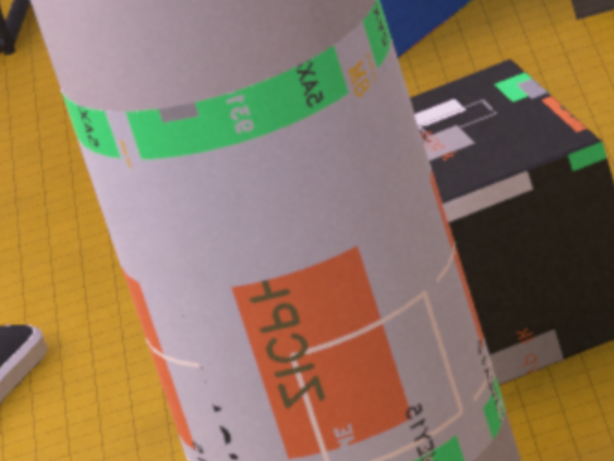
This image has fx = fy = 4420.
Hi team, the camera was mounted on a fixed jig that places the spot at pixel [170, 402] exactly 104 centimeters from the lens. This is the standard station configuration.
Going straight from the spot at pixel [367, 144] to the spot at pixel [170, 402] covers 9 centimeters.
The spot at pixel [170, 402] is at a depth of 104 centimeters.
